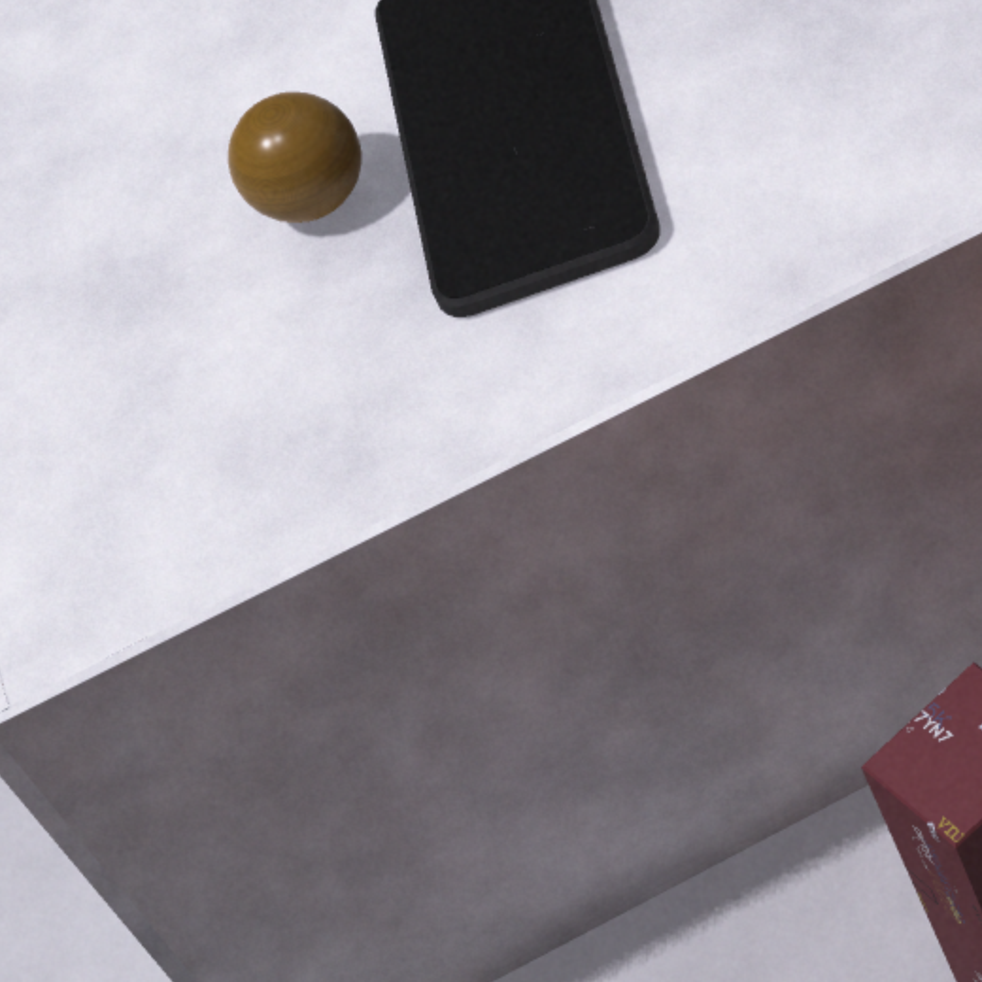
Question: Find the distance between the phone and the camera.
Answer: 978 mm.

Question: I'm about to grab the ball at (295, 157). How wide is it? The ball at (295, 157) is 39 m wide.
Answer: About 39 mm, going by the photo. Is 39 m a typo?

